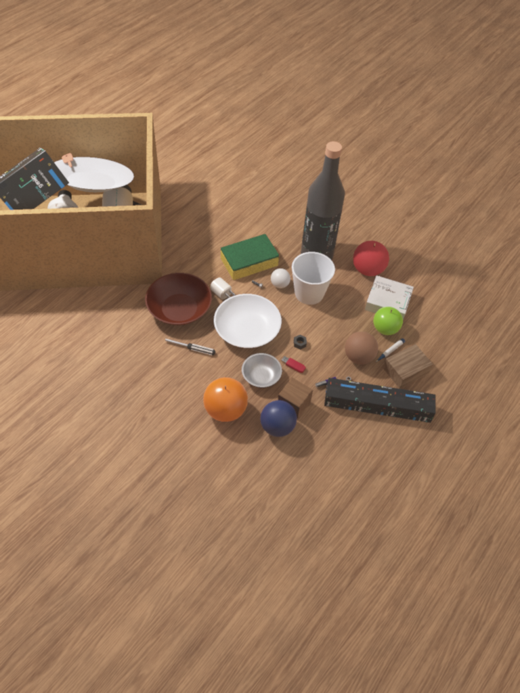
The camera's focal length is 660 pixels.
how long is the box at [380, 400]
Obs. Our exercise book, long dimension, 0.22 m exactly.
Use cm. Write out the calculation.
Depth ~ 126.6 cm
Opposite edges: (325, 391), (434, 408)
Apparent size = sqrt((434 - 325)**2 + (408 - 391)**2) = 110 px
Physical size = depth * apparent size / focal length = 126.6 * 110 / 660 = 21.1 cm
